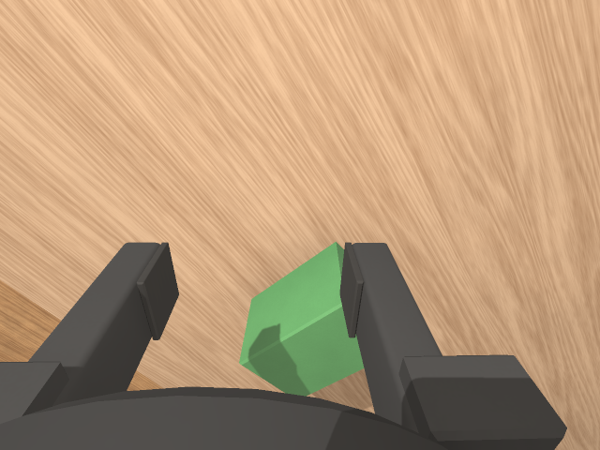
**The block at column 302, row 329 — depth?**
17.1 centimetres

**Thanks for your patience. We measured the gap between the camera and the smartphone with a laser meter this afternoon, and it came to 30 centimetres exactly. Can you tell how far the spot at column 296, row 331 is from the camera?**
17.2 centimetres

